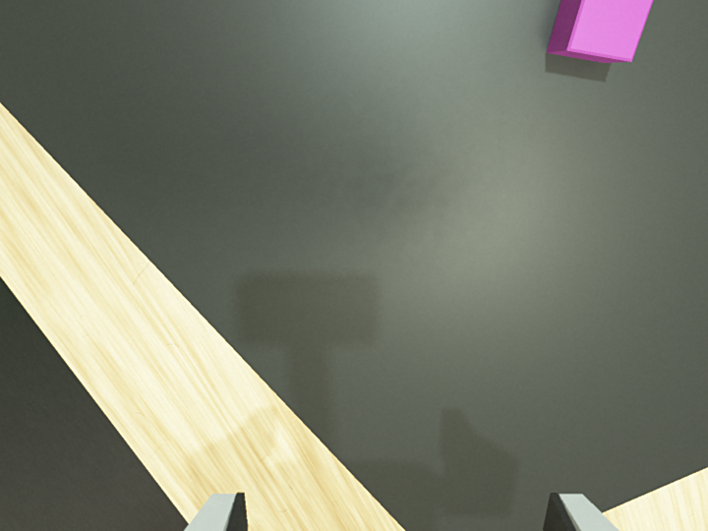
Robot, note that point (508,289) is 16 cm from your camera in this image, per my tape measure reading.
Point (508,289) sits 16 cm from the camera.
